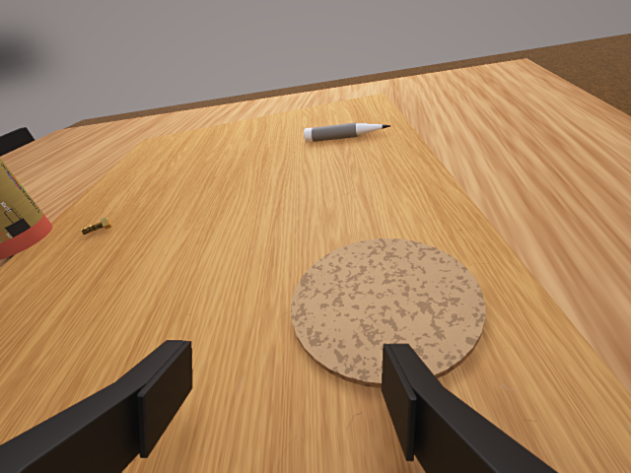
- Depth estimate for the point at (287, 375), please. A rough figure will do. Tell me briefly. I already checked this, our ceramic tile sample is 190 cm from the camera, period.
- Roughly 16 cm.
